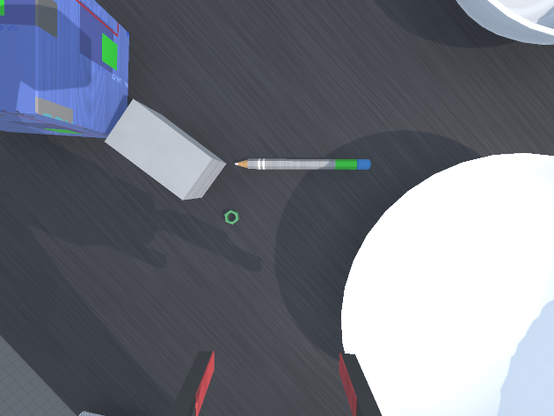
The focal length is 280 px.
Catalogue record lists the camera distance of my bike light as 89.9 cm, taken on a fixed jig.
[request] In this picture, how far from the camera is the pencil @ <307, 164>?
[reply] ~20.8 cm
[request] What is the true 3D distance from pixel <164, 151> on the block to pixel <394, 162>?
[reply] ~16.2 cm
